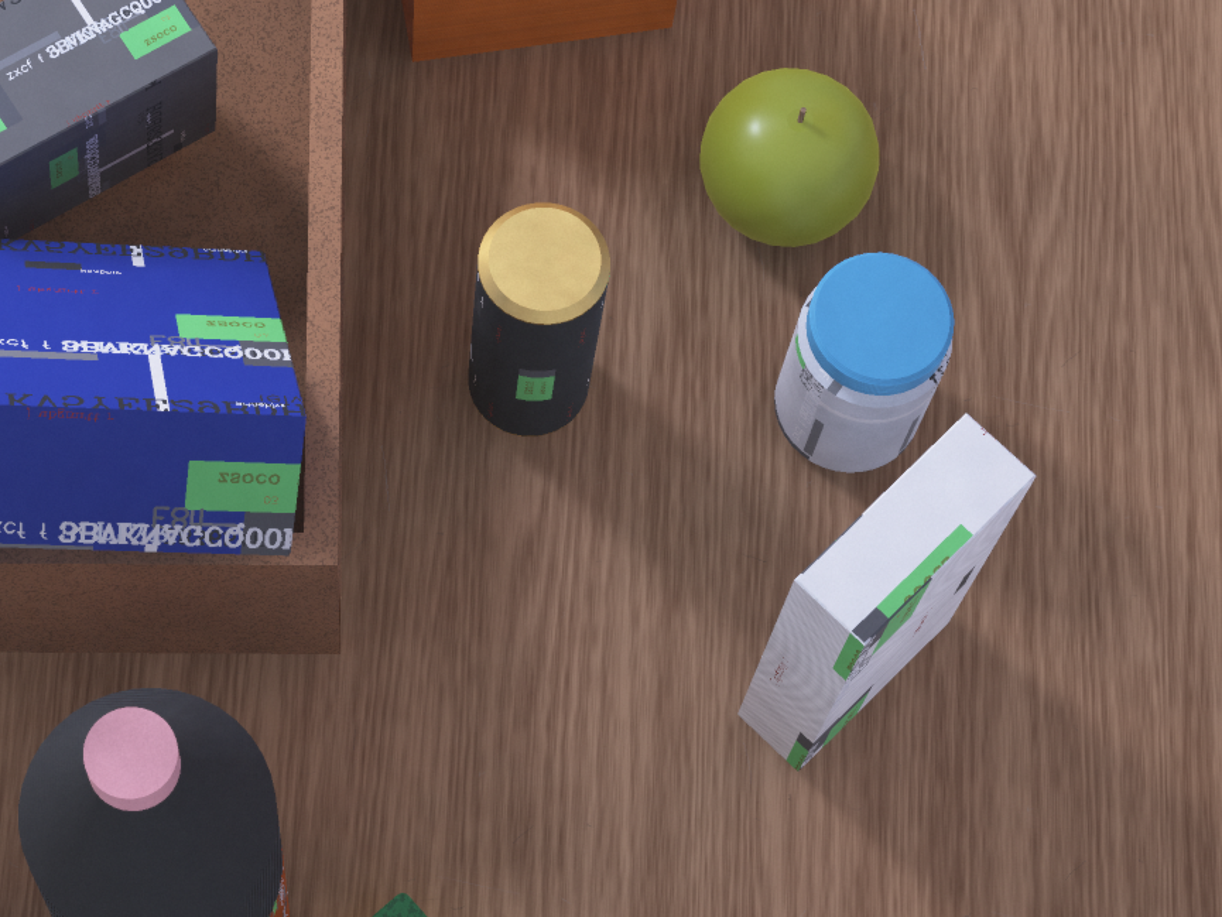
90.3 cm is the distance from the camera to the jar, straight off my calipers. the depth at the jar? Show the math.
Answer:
Depth = 90.3 cm (given)
So the depth is 90.3 cm.
